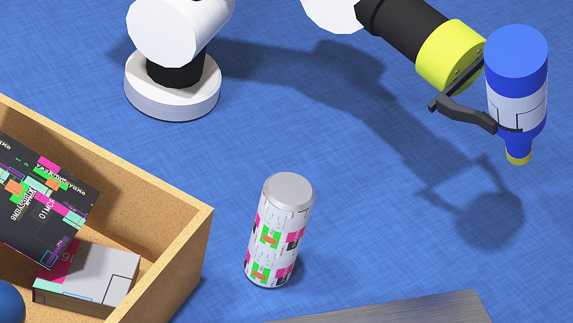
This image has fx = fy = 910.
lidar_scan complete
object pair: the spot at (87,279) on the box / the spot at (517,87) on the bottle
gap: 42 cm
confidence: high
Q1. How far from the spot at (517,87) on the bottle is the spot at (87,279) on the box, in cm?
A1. 42 cm

